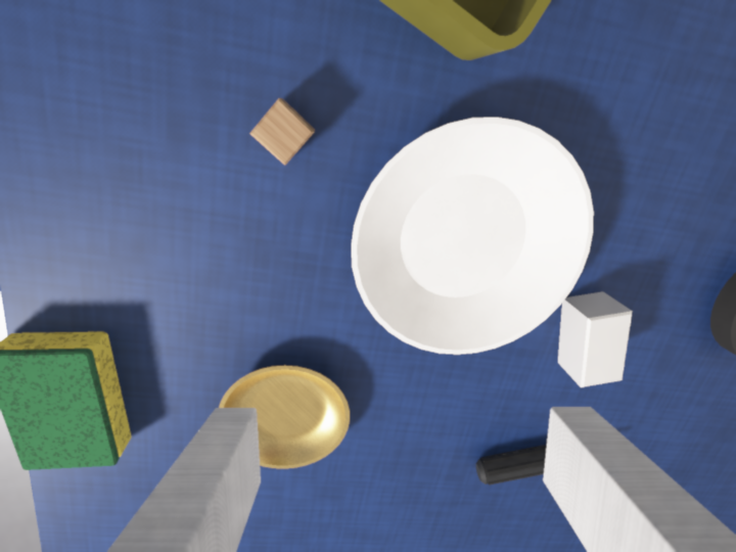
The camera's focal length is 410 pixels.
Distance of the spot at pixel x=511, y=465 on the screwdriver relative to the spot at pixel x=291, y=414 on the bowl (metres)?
0.177
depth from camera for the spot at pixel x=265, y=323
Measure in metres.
0.272
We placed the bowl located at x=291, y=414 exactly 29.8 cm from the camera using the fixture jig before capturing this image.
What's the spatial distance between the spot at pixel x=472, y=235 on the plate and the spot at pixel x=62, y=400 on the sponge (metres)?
0.27
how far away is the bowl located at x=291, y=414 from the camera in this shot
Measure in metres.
0.298
